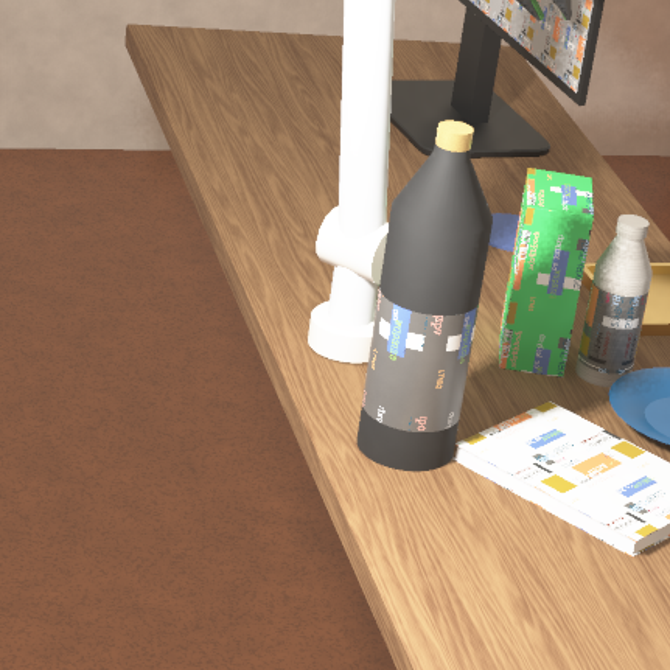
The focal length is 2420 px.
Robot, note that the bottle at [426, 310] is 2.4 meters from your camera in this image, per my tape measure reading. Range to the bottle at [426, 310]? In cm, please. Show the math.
Depth = 240.0 cm (your figure)
No estimate is needed, so the answer is 240.0 cm.
